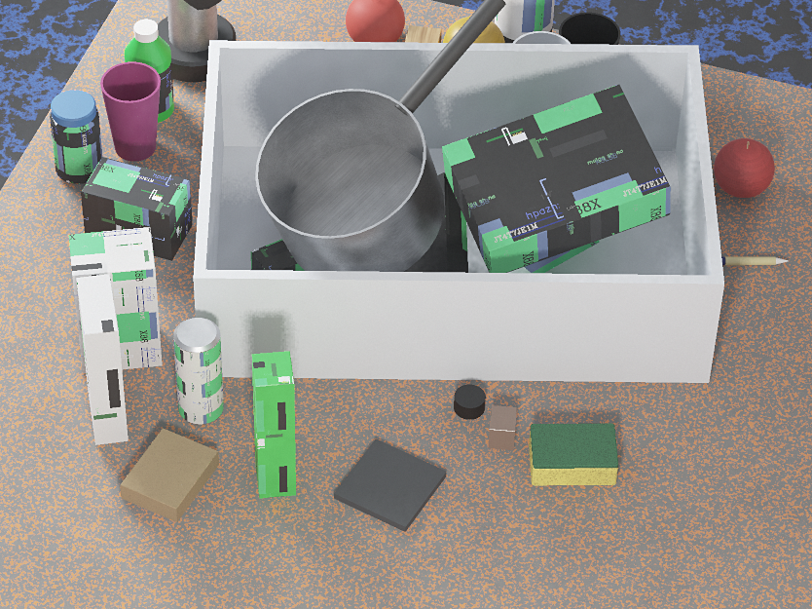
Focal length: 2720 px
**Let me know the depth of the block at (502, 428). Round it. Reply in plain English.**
The distance between the lens and the block at (502, 428) is 310 cm.

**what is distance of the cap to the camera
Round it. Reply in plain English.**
The cap sits 315 cm from the camera.

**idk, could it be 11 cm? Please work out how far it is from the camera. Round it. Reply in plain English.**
The camera is separated from the cap by 315 cm.

